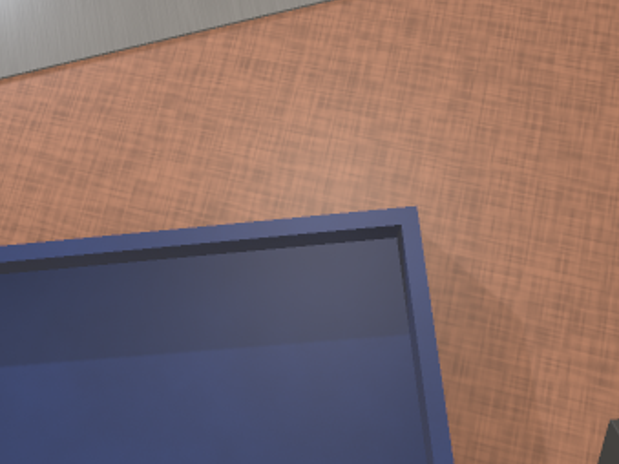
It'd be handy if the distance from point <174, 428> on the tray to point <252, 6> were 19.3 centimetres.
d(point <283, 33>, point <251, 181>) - 7.9 centimetres.
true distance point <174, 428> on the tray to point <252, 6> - 20.7 centimetres.
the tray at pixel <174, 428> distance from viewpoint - 31.5 centimetres.
